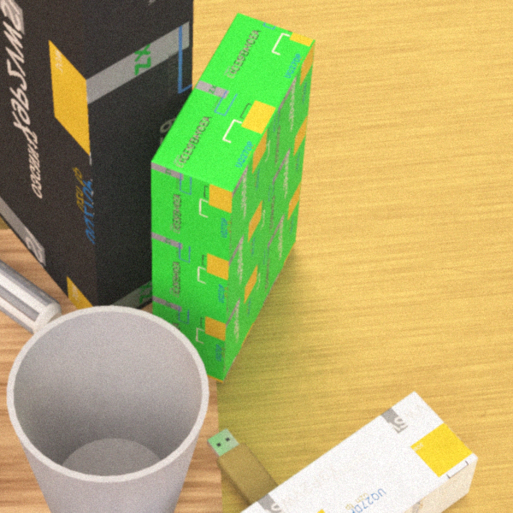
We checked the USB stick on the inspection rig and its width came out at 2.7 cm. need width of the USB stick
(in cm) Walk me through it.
Actual size: about 2.7 cm (from the question)
Answer: 2.7 cm
